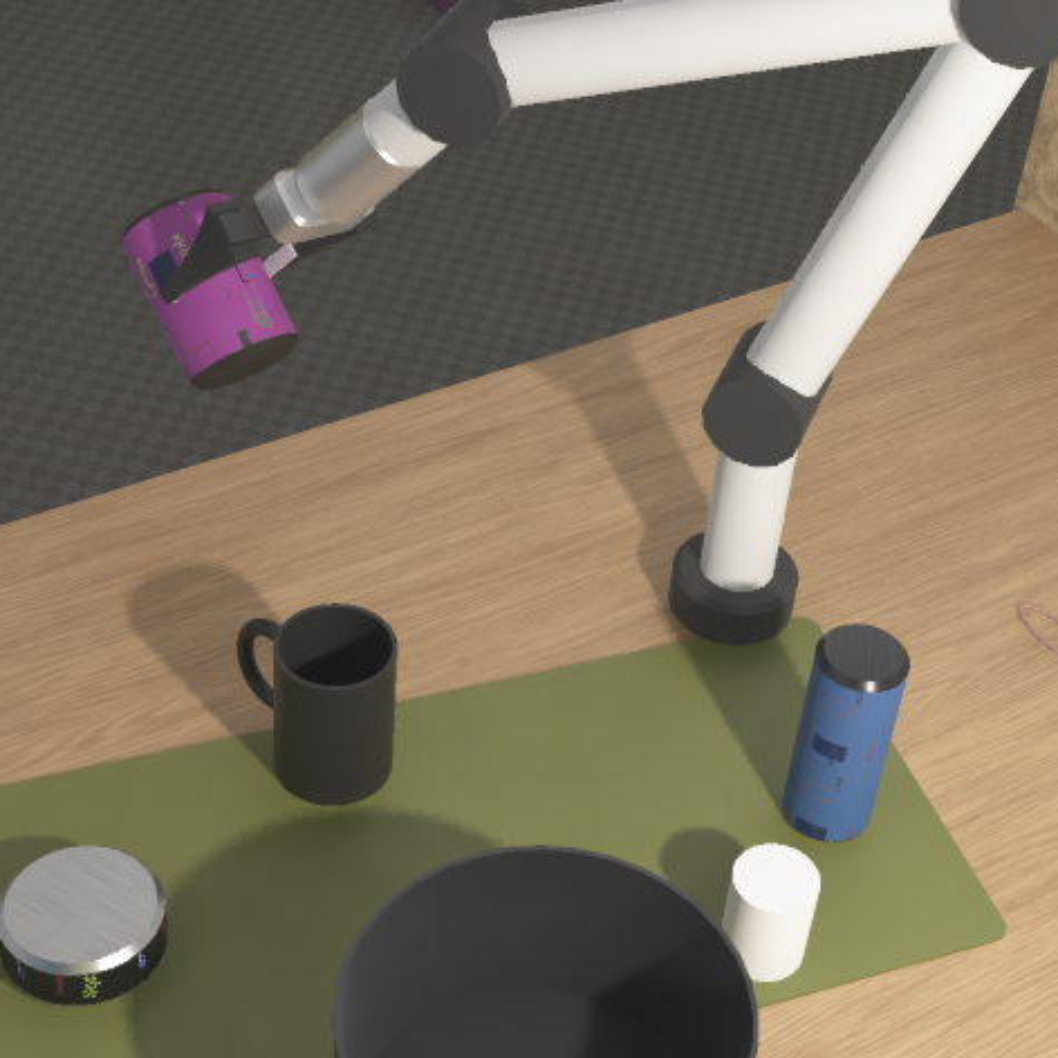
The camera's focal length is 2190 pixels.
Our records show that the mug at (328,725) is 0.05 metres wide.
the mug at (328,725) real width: 0.05 metres
